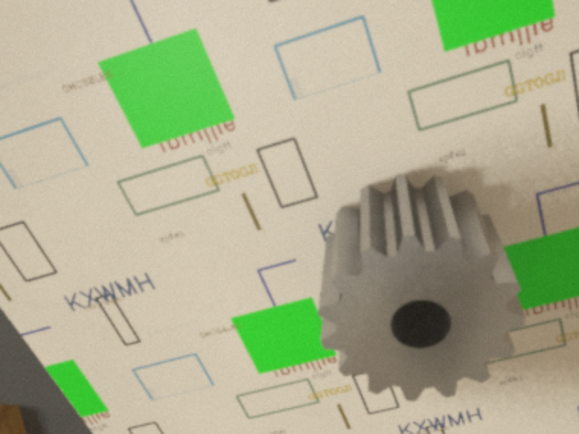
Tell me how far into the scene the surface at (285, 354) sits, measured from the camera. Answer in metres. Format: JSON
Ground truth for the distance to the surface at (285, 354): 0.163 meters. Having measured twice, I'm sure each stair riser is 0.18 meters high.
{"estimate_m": 0.163}
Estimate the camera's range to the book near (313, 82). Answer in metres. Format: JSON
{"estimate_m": 0.128}
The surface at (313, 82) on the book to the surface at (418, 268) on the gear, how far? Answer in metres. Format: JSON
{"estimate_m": 0.046}
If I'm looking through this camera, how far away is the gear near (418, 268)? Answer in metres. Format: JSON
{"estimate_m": 0.113}
